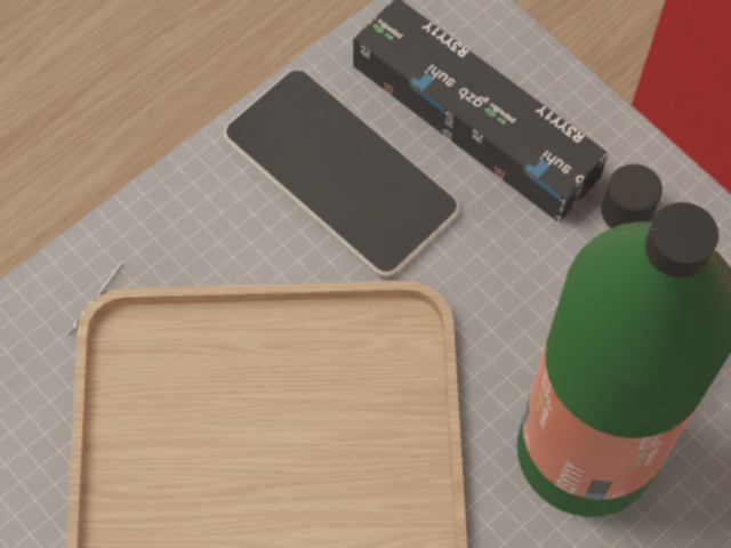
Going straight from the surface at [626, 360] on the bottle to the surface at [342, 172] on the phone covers 35.3 cm.
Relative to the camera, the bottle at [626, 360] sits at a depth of 71.8 cm.
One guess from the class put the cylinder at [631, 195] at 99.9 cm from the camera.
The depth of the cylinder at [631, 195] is 98.5 cm.
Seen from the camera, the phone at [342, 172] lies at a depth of 102.4 cm.
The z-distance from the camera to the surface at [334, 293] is 98.4 cm.
